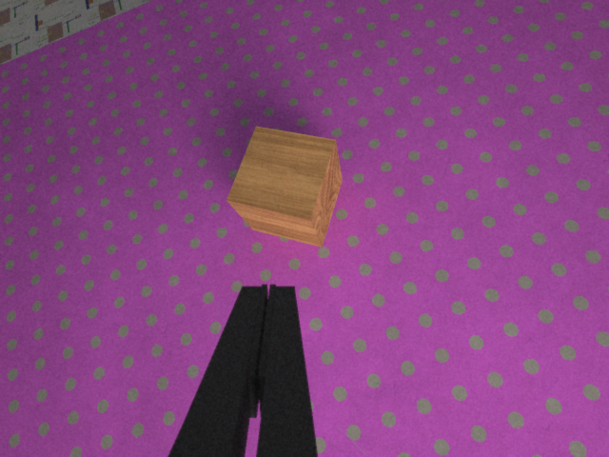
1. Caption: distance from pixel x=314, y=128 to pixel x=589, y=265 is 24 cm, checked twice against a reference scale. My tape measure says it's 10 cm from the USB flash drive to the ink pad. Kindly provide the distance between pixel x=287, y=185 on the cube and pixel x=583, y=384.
23.2 cm
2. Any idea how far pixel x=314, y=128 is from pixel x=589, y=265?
24 cm
